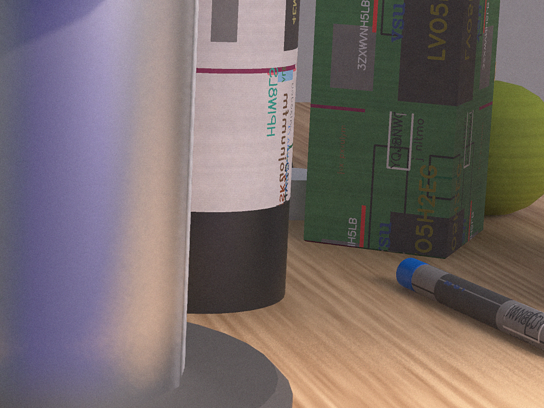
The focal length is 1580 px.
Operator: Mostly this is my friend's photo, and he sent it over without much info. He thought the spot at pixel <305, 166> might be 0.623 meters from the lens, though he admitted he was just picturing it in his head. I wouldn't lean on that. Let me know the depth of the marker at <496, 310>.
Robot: About 0.599 meters
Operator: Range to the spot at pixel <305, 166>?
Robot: About 0.955 meters
